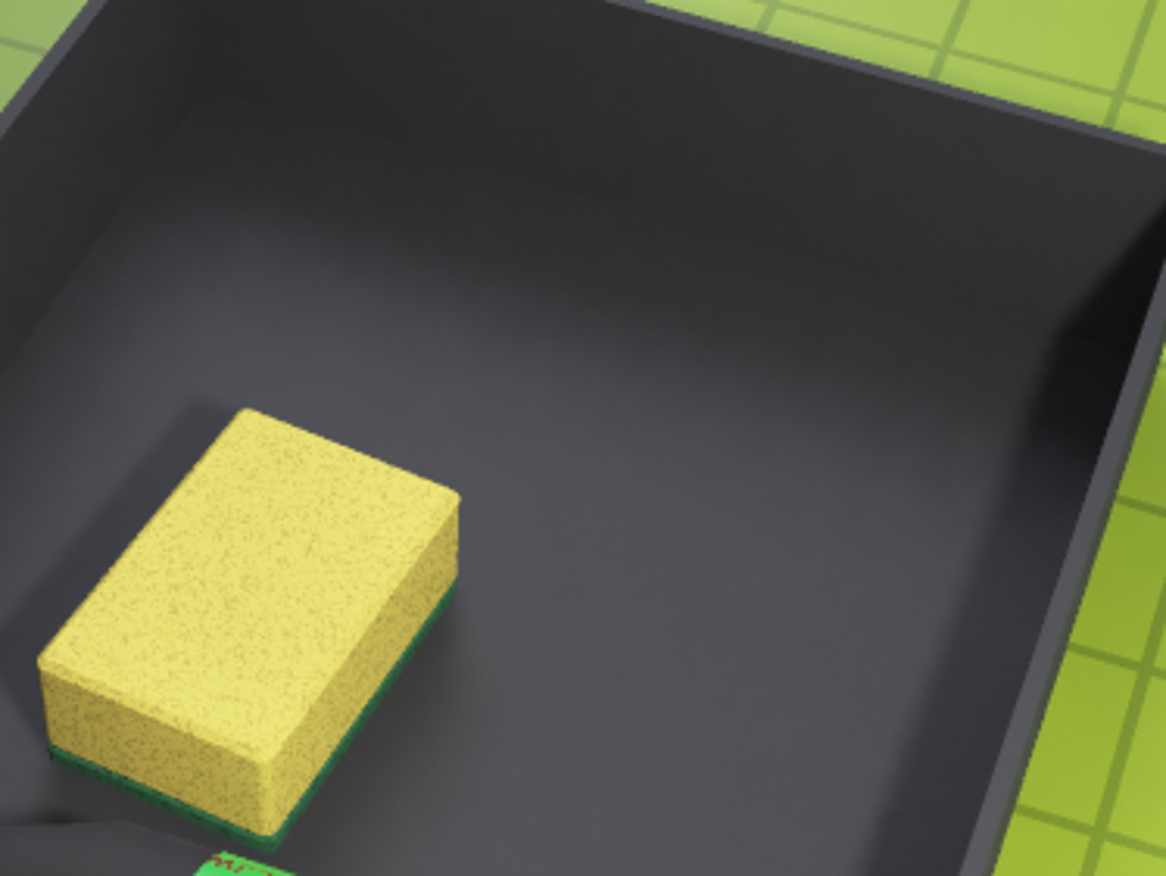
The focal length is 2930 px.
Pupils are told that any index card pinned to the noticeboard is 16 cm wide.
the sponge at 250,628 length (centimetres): 10.2
